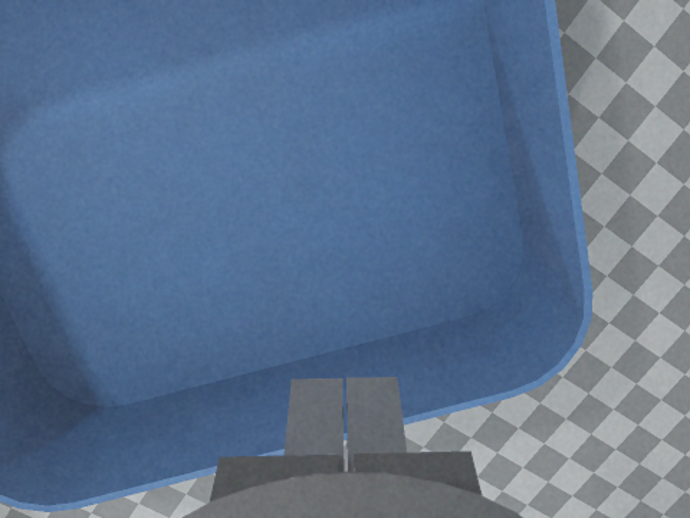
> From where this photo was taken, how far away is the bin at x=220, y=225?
It's 321 millimetres away.
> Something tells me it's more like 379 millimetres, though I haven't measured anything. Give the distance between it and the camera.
I'd say 321 millimetres.
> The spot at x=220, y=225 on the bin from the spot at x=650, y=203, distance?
Approximately 236 millimetres.
